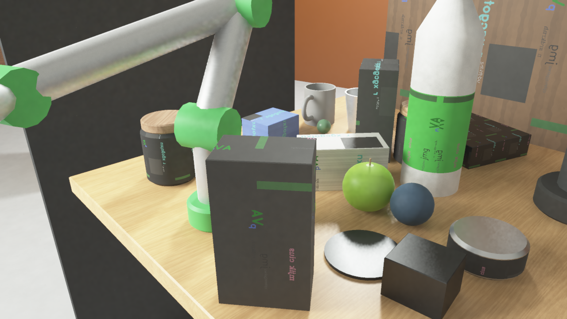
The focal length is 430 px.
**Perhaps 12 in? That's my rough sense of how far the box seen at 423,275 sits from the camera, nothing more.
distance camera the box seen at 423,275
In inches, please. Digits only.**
16.3

